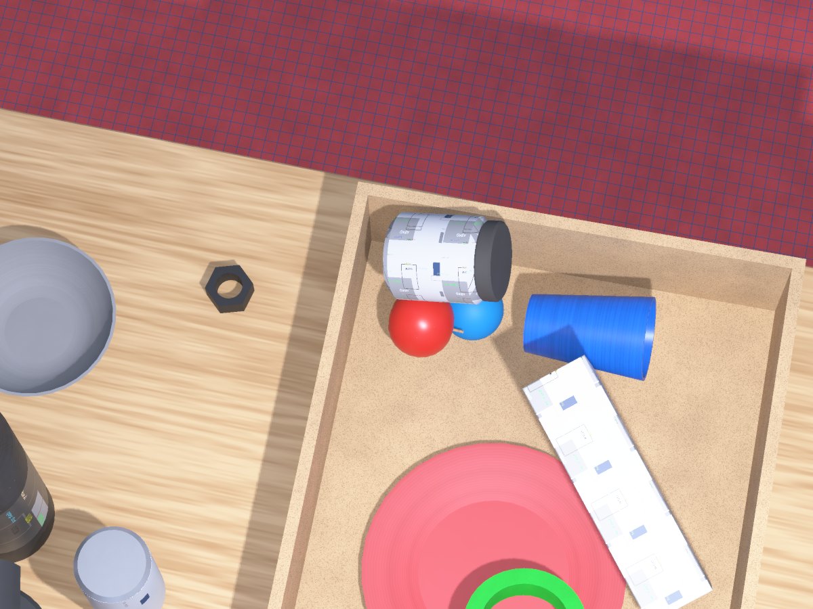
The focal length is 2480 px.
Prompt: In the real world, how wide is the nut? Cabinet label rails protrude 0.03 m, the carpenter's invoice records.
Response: 0.04 m

